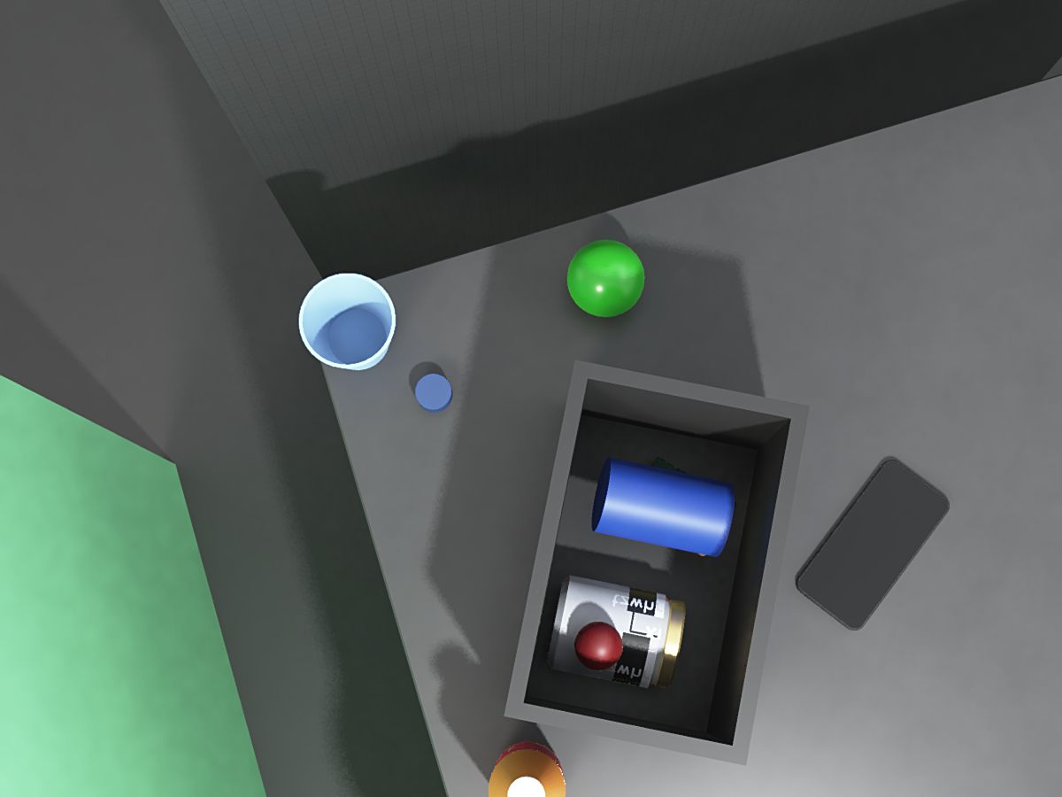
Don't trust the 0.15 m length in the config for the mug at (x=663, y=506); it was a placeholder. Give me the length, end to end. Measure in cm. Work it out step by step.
Depth ≈ 146.3 cm
Opposite edges: (596, 493), (731, 521)
Apparent size = √((731 − 596)² + (521 − 493)²) = 138 px
Focal length ≈ 1650 px
Physical size = depth × apparent size ÷ focal length = 146.3 × 138 ÷ 1650 = 12.2 cm
